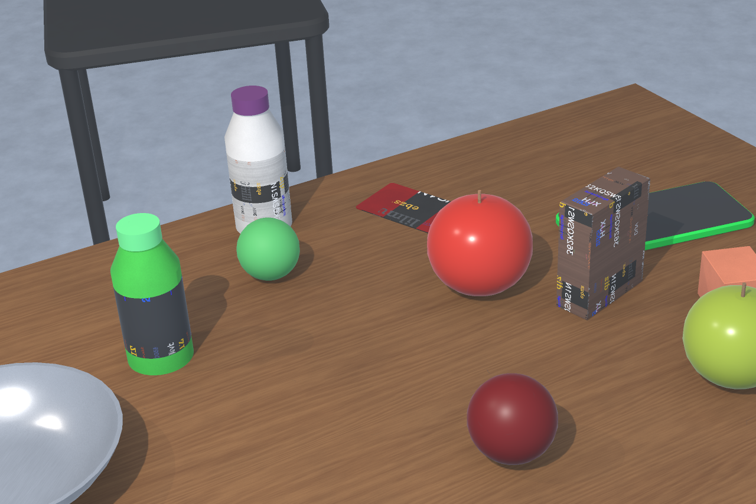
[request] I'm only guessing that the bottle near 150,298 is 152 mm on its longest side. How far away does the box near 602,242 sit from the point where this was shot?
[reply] 891 mm
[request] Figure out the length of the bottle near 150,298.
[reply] 119 mm
